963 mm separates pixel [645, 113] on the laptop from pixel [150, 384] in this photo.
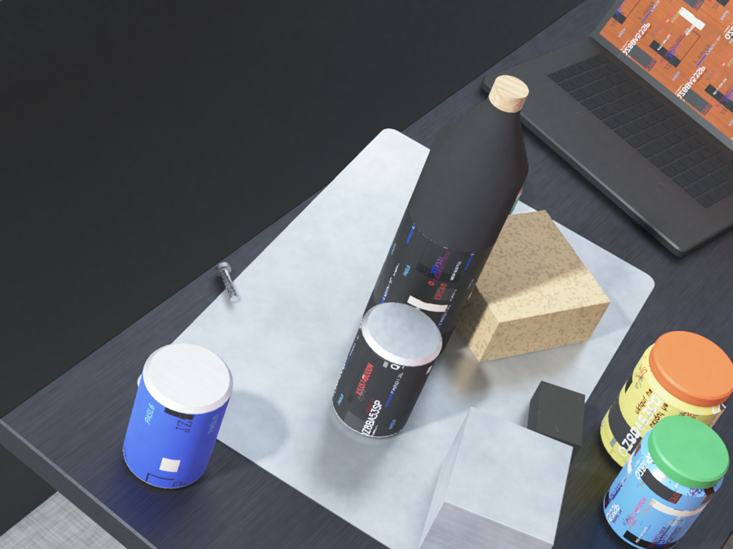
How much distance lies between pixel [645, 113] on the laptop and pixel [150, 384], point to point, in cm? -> The direct distance between pixel [645, 113] on the laptop and pixel [150, 384] works out to 96.3 centimetres.
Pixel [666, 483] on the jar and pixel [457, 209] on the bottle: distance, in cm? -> From pixel [666, 483] on the jar to pixel [457, 209] on the bottle it is 33 centimetres.
